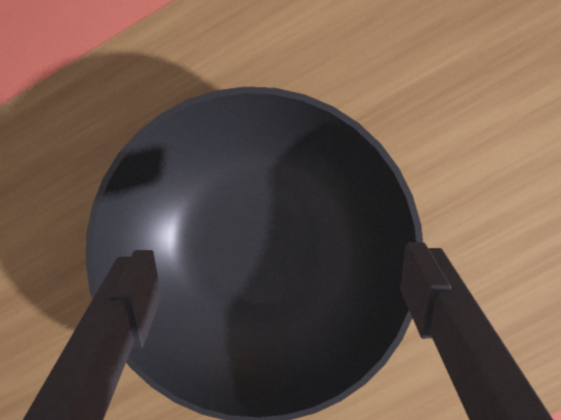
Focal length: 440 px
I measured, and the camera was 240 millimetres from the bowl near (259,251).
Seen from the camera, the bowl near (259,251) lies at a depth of 240 millimetres.
